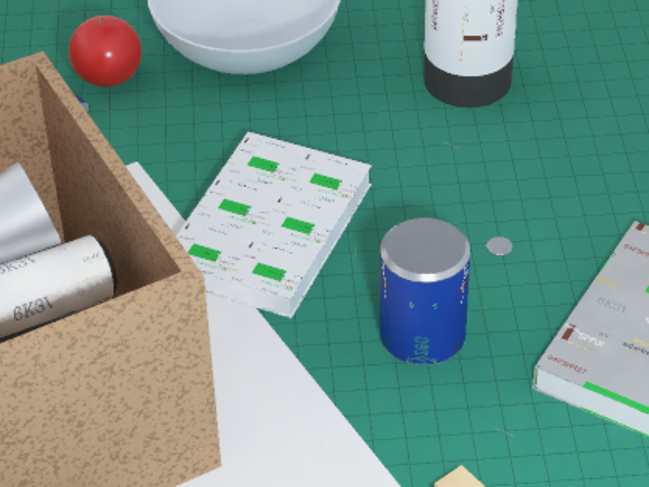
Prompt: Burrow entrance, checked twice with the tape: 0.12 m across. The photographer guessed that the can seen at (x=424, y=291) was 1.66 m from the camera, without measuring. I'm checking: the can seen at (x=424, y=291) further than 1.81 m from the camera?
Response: nope

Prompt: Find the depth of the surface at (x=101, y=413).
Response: about 1.35 m

